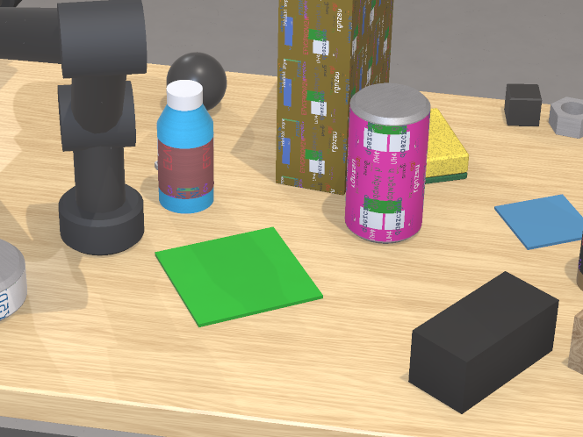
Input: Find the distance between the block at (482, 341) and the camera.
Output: roughly 122.1 centimeters
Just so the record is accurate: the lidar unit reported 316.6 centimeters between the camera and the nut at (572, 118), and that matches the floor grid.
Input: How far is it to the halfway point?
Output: 158.3 centimeters
